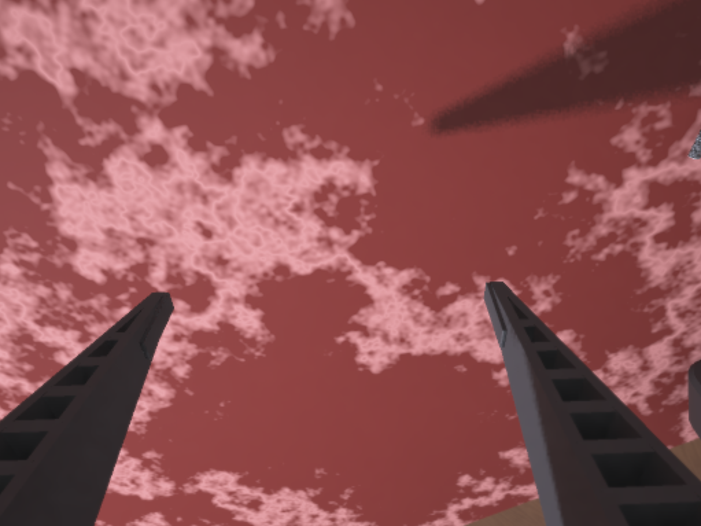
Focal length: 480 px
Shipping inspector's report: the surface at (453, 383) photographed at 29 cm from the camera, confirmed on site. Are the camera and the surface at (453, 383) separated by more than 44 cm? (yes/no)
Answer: no
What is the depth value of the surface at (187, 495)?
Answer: 36.1 cm
